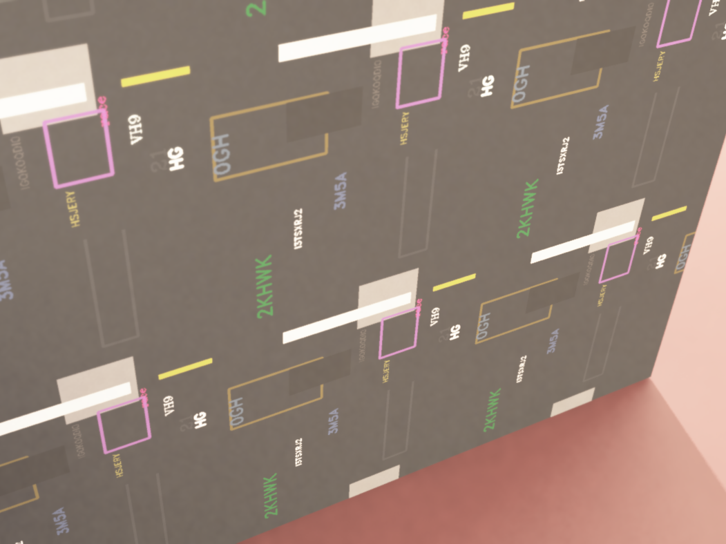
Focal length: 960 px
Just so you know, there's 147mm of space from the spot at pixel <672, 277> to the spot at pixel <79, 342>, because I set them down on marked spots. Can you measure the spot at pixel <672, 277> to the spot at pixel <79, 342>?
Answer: 147mm
